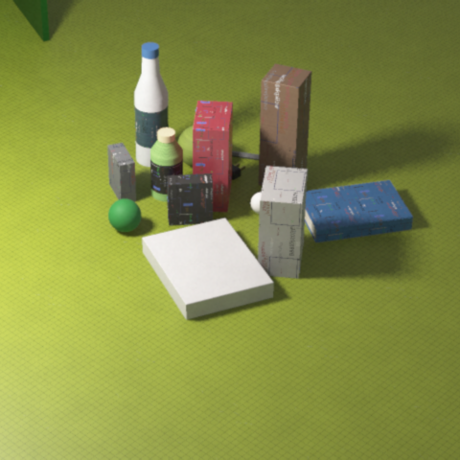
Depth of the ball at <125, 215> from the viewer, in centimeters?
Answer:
Around 240 centimeters.
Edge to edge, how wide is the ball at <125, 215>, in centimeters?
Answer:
Around 6 centimeters.
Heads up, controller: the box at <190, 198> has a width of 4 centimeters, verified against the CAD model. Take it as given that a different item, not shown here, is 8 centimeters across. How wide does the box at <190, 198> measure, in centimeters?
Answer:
4 centimeters.
